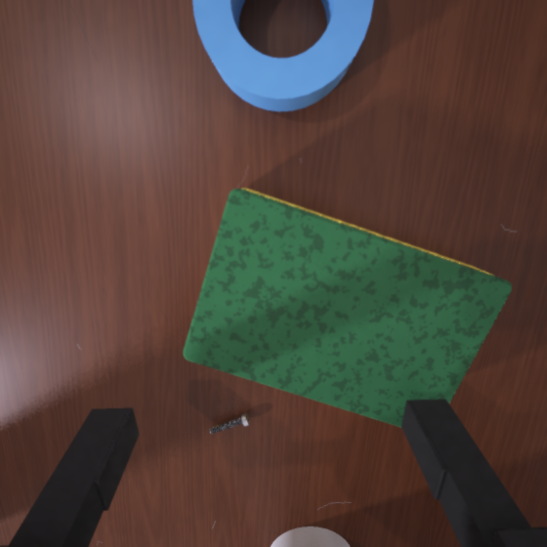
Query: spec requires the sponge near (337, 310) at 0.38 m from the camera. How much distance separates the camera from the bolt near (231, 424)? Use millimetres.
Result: 158
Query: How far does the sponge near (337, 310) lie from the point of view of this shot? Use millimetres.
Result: 119
